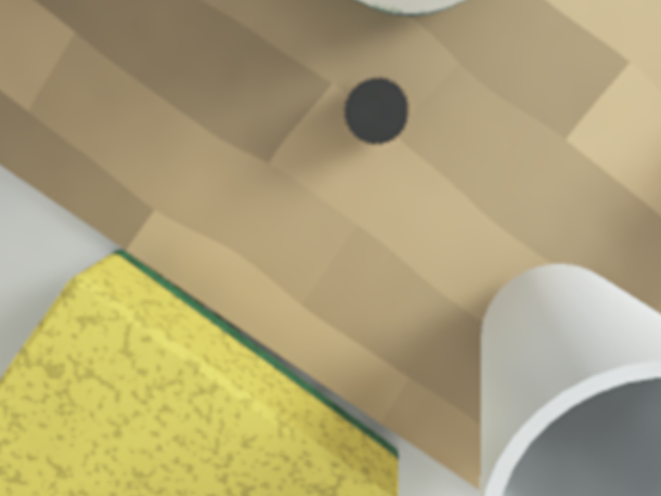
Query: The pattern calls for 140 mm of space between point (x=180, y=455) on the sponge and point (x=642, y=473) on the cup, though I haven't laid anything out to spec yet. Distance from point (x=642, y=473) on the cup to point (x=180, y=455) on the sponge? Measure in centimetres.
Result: About 12.5 cm.
